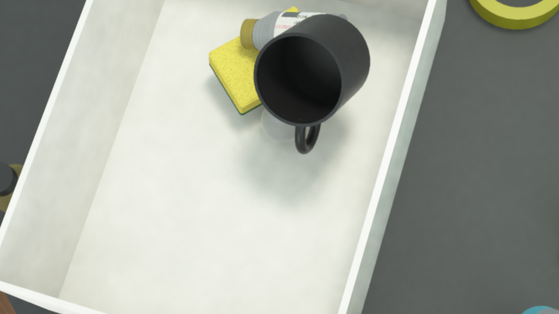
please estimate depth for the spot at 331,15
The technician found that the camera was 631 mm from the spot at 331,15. 631 mm
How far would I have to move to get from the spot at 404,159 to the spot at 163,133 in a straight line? ~179 mm
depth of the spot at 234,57 ~688 mm
